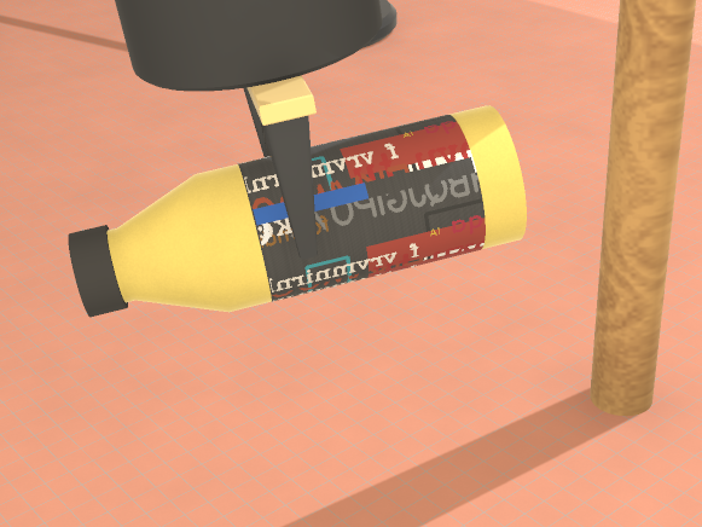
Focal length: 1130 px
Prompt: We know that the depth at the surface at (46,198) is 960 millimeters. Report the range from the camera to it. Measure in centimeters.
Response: 96

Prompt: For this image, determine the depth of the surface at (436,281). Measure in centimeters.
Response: 81.2

